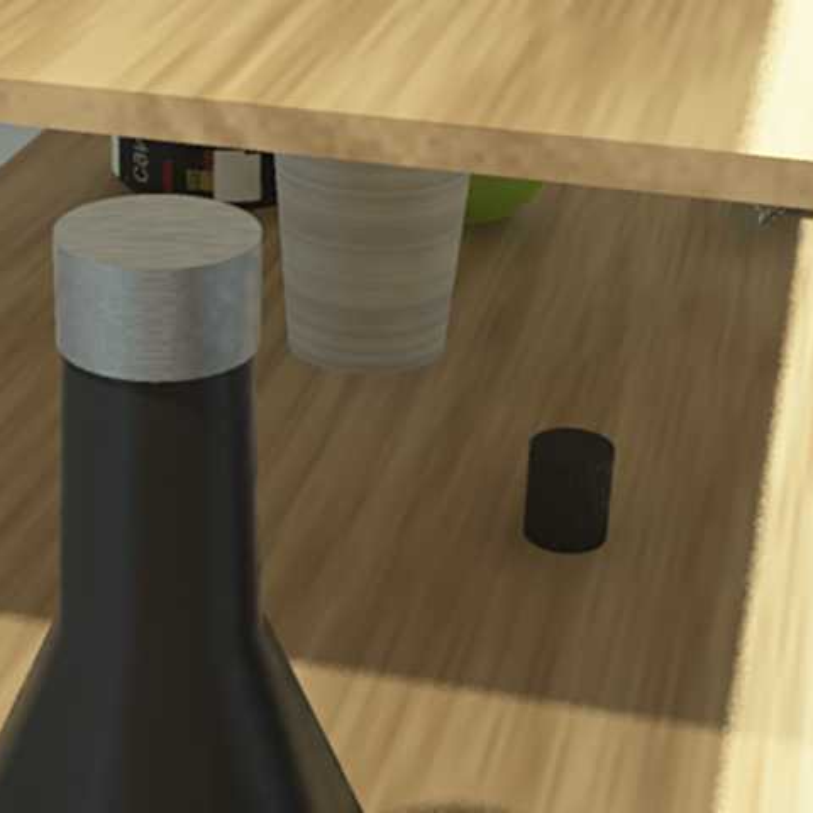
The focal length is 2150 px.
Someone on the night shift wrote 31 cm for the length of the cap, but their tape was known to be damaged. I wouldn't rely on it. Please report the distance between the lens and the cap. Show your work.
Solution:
Actual span ≈ 3.0 cm
Edge pixels: (564, 553), (573, 428)
Apparent span = √((573 − 564)² + (553 − 428)²) = 125 px
Depth = focal length × actual span / apparent span = 2150 × 3.0 / 125 = 51.6 cm
